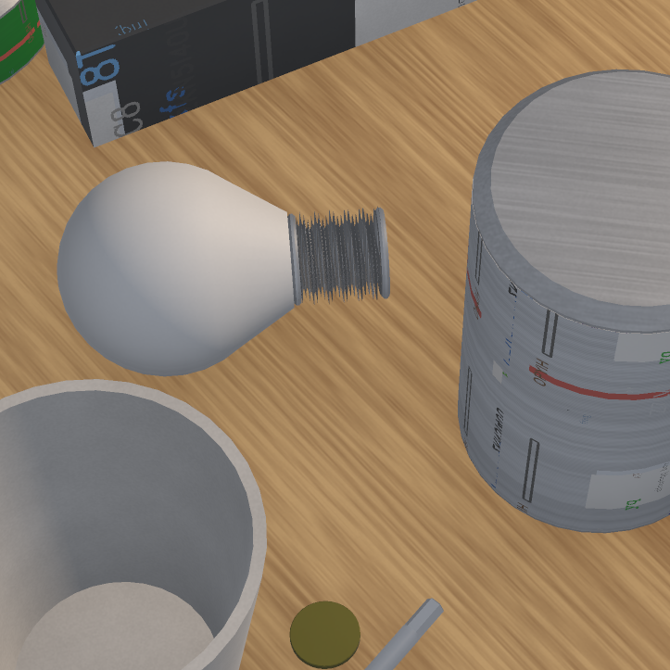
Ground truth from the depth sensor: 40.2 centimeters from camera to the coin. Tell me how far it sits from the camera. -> 40.2 centimeters
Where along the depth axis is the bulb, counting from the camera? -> about 40.1 centimeters
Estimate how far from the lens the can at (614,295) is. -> about 34.5 centimeters
